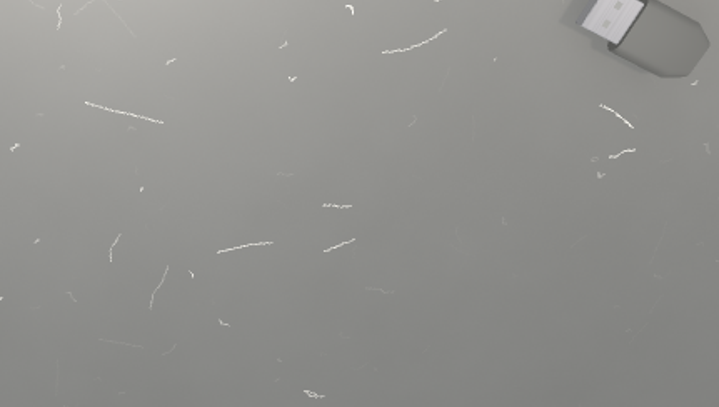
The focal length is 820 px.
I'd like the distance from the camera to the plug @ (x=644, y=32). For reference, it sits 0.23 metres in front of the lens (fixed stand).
0.23 metres
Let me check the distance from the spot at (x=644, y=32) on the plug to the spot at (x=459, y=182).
0.062 metres
